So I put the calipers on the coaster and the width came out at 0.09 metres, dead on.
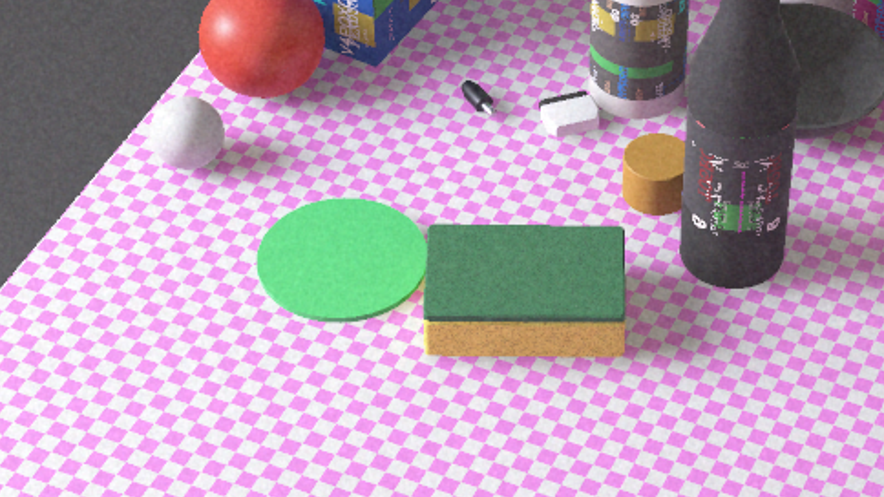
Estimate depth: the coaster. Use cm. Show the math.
Physical size ≈ 9.0 cm (as stated)
Edge pixels: (256, 260), (424, 260)
Apparent size = 424 - 256 = 168 px
Focal length ≈ 2670 px
Depth = focal length · physical size / apparent size = 2670 · 9.0 / 168 = 143.0 cm
